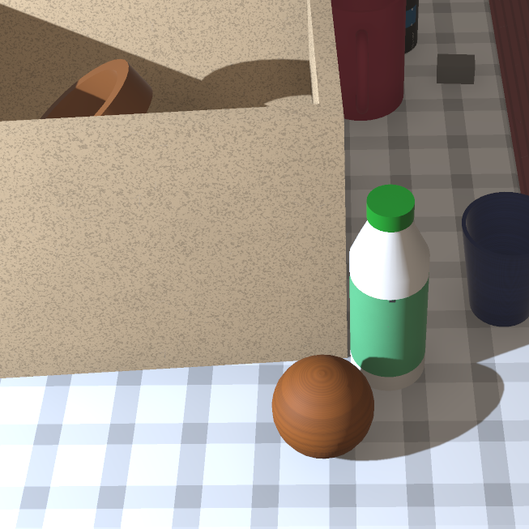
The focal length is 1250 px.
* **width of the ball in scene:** 6 cm
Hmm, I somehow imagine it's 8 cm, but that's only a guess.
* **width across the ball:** 6 cm
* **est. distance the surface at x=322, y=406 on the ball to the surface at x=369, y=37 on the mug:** 36 cm
